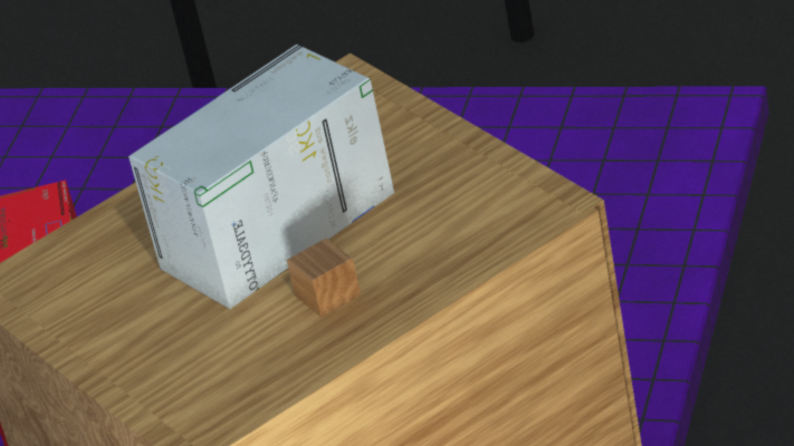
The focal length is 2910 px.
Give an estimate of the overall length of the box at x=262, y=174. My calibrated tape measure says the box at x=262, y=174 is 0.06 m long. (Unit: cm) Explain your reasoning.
True span = 6.0 cm, as given
Answer: 6.0 cm
